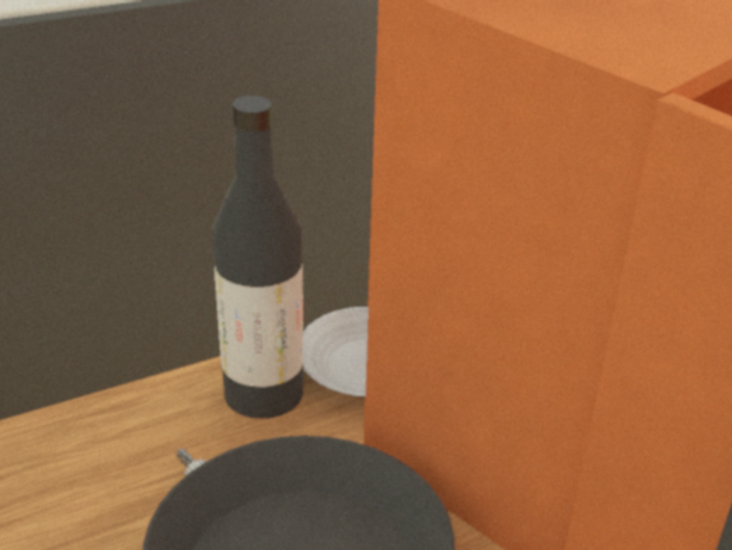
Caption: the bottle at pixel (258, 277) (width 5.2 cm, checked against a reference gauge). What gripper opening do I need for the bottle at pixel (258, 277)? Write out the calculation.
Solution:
Physical size = 5.2 cm (from the question)
No estimate is needed, so the answer is 5.2 cm.
